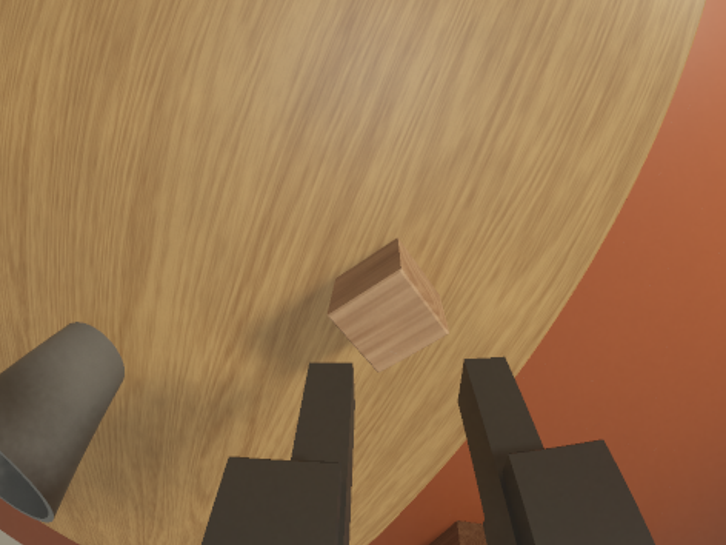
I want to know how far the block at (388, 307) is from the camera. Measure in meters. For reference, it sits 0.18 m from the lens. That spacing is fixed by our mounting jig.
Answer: 0.18 m.
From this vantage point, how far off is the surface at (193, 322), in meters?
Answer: Roughly 0.238 m.
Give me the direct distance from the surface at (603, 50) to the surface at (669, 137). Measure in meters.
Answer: Roughly 1.21 m.
